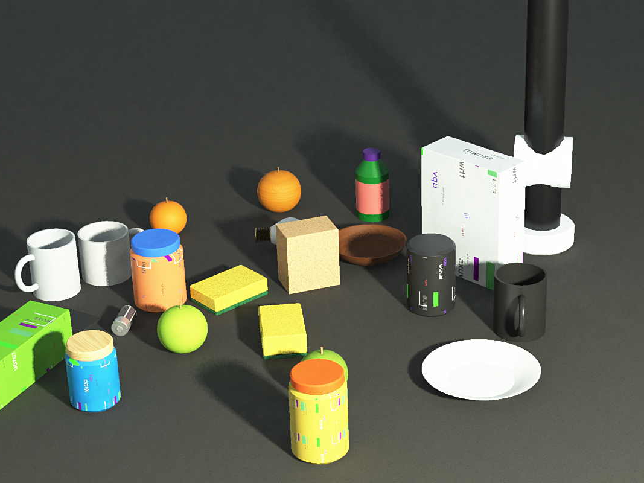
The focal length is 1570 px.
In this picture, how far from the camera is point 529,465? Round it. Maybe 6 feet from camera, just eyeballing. 7 feet
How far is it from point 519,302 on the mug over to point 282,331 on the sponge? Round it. 1 foot
